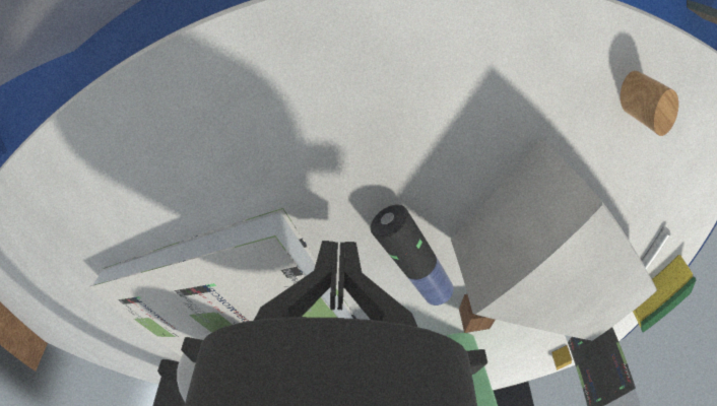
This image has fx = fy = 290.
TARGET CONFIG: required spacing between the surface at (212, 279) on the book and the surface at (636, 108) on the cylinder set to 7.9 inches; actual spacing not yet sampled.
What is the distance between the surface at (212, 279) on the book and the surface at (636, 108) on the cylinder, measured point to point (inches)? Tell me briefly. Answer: Looks like 8.8 inches.
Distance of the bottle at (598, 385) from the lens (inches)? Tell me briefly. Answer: 6.3 inches or so.
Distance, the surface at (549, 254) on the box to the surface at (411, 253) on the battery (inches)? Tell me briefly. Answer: About 2.3 inches apart.
